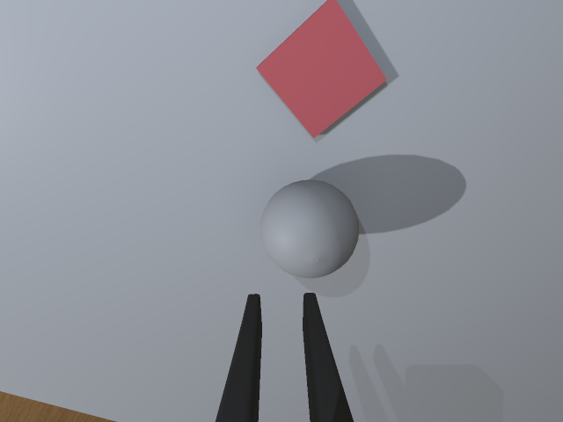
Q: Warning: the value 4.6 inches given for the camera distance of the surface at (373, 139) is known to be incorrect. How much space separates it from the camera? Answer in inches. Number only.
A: 9.1
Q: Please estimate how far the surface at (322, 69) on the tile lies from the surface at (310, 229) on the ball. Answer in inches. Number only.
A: 3.8
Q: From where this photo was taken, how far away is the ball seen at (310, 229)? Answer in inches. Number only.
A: 7.6
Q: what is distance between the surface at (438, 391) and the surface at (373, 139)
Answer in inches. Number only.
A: 13.3
